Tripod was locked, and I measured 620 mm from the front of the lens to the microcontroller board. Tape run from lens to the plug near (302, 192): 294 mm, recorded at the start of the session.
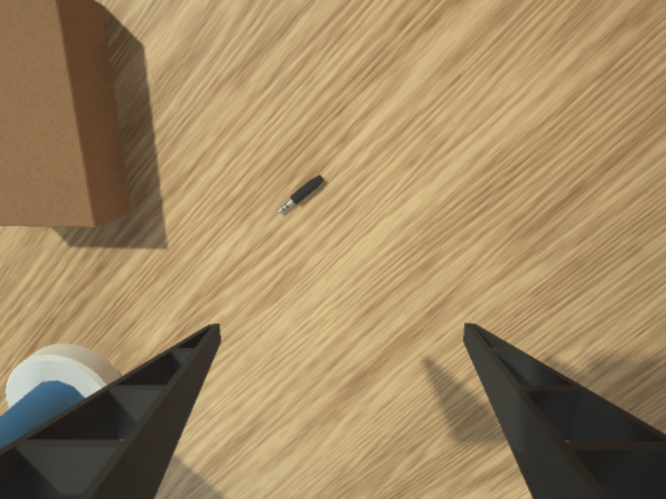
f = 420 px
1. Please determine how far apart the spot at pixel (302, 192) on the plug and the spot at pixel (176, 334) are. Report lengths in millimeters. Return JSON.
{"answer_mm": 160}
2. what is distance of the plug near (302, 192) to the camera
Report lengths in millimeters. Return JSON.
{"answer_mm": 294}
